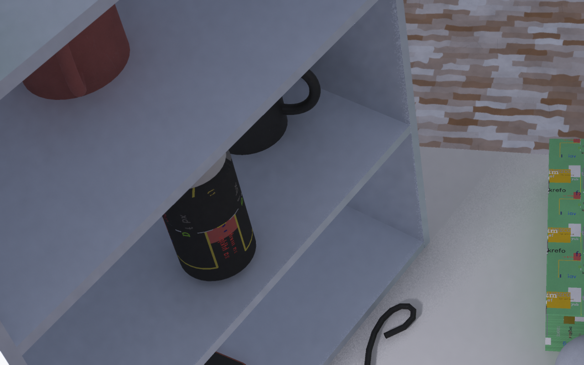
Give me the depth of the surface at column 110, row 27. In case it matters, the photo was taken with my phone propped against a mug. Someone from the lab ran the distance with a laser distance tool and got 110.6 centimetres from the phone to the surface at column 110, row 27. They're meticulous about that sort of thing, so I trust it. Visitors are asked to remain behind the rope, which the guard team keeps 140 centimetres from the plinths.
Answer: 110.6 centimetres.
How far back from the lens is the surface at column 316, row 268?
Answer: 150.8 centimetres.
